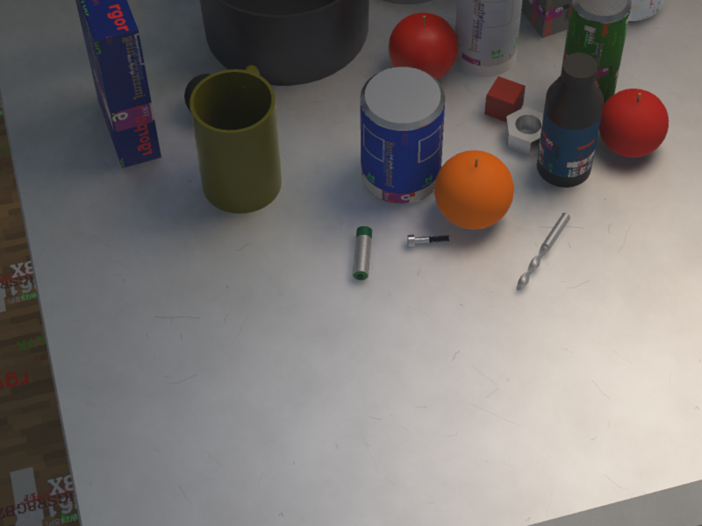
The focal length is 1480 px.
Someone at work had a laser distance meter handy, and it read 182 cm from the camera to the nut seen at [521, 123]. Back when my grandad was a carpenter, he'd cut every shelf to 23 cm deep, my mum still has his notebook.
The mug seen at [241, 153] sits 167 cm from the camera.
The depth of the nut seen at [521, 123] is 182 cm.
